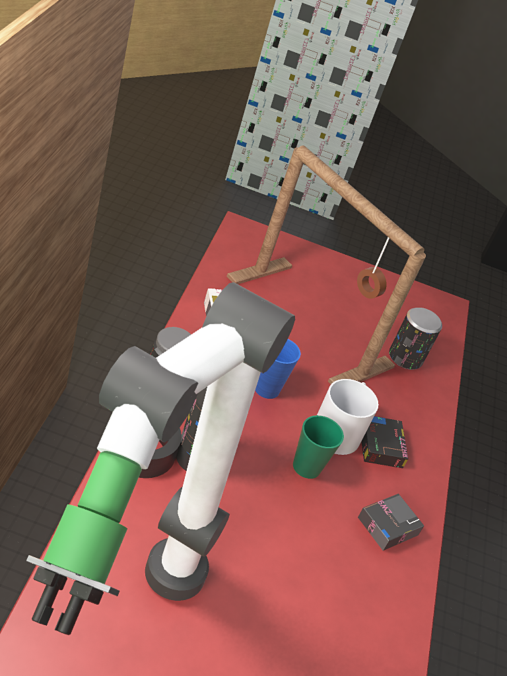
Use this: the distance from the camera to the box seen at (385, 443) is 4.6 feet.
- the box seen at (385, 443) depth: 4.6 feet
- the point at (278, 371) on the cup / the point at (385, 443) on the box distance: 0.6 feet
